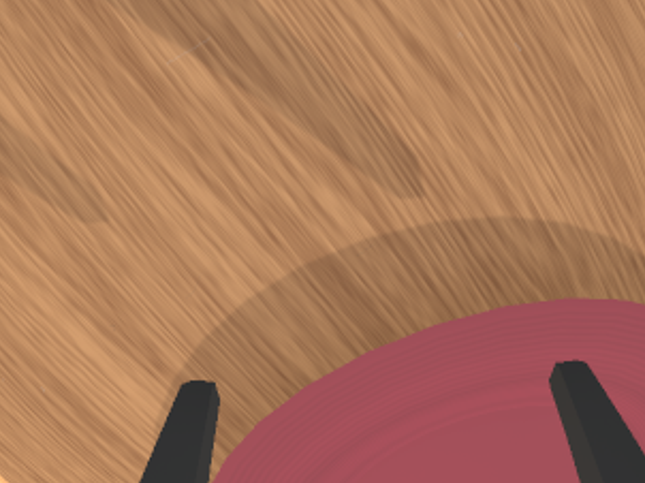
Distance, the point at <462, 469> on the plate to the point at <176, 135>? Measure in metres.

Approximately 0.135 m

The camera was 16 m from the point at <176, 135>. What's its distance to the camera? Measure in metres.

16 m can't be right. It looks like about 0.126 m.

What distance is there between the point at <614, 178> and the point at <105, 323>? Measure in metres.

Approximately 0.148 m

